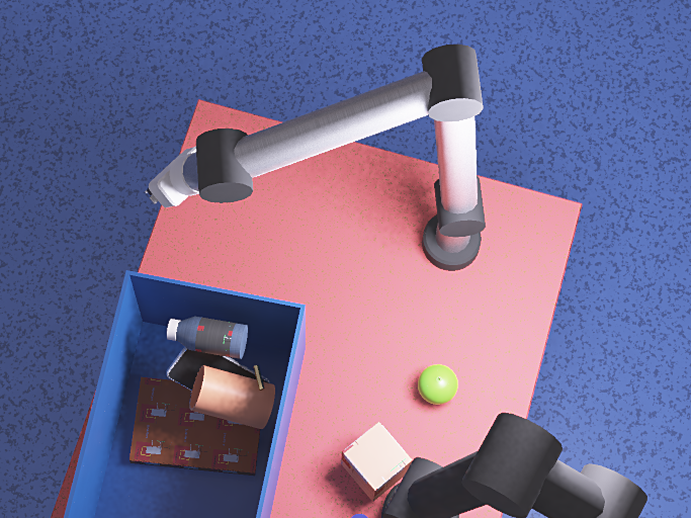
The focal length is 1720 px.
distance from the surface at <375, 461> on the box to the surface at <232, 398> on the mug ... 0.23 meters.
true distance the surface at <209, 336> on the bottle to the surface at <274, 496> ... 0.28 meters.
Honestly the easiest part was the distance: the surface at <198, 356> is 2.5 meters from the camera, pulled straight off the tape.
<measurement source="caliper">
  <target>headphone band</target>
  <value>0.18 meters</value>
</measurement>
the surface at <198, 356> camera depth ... 2.5 meters.
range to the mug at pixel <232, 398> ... 2.46 meters.
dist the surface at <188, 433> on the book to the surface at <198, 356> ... 0.13 meters.
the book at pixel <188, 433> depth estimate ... 2.56 meters.
